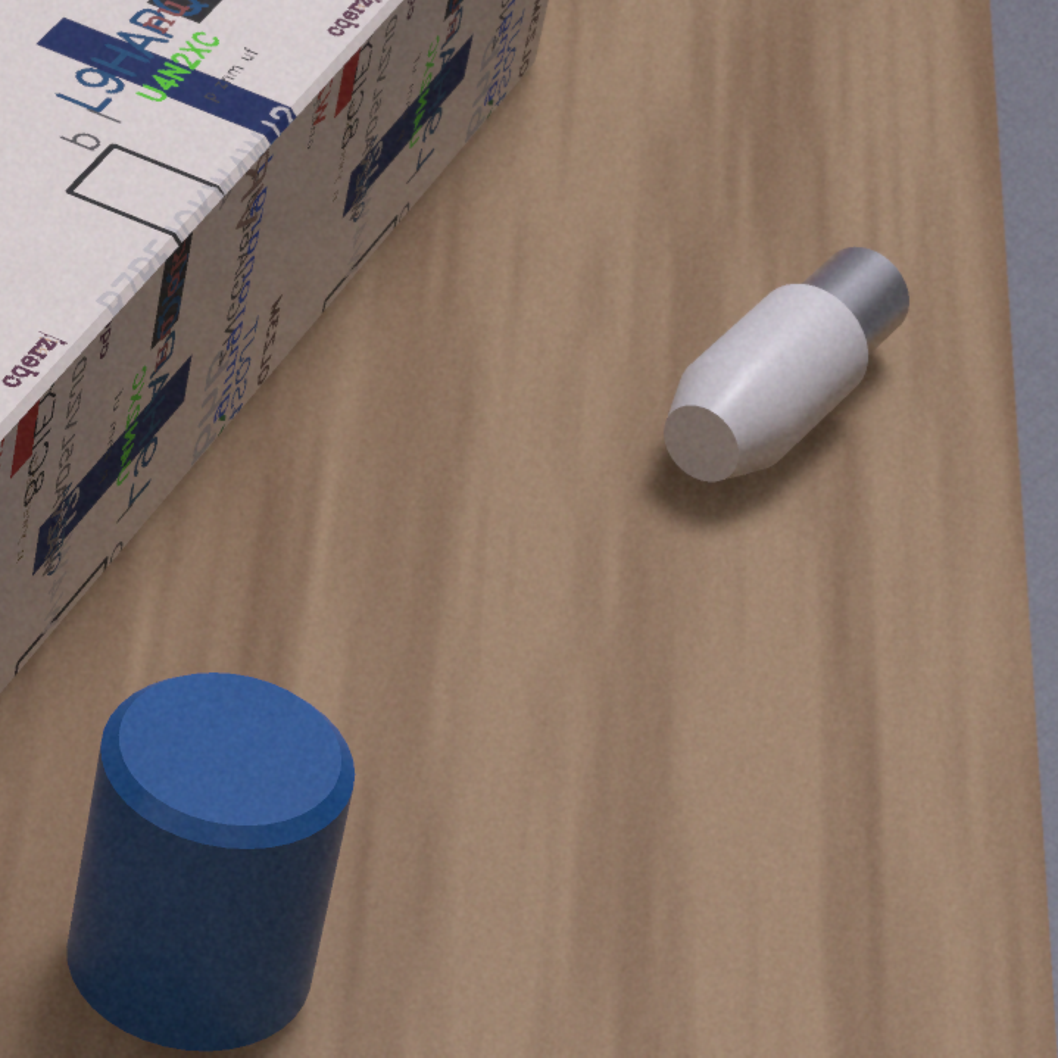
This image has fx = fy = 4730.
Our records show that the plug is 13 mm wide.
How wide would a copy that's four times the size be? 52 mm
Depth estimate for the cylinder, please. 391 mm
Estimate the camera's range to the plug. 476 mm
